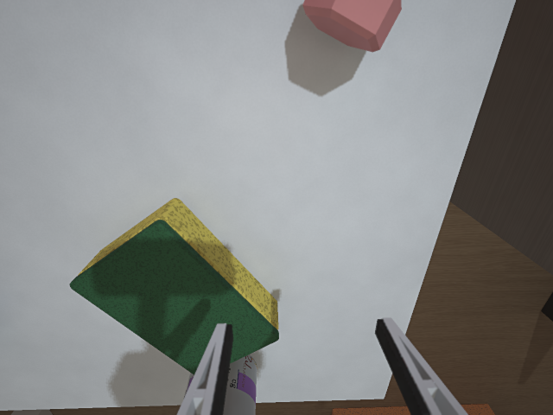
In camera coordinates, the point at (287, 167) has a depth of 15 cm.
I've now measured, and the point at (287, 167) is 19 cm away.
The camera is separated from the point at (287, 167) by 19 cm.
